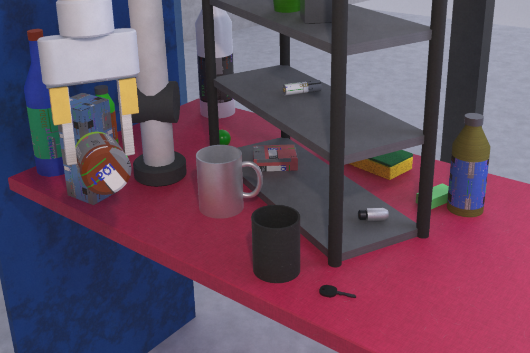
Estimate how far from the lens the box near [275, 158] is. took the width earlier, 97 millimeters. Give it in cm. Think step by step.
Real span ≈ 9.7 cm (given)
Edge pixels: (253, 158), (297, 157)
Span in pixels = √((297 − 253)² + (158 − 157)²) = 44 px
Focal length ≈ 670 px
Depth = focal length × real span ÷ span in pixels = 670 × 9.7 ÷ 44 = 147.7 cm
